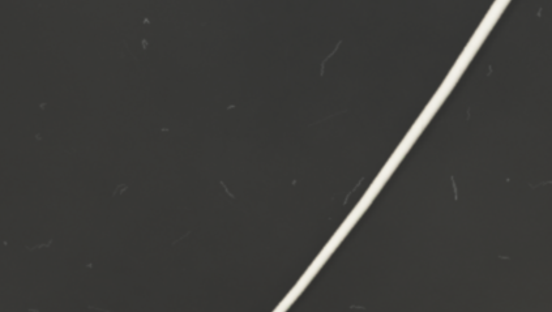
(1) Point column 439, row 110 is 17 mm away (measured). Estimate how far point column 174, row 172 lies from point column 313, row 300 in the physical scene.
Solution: 6.3 centimetres.
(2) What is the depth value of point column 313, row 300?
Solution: 20.8 centimetres.
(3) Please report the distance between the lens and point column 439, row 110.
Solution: It looks closer to 17.4 centimetres, so I'd double-check that 17 mm.
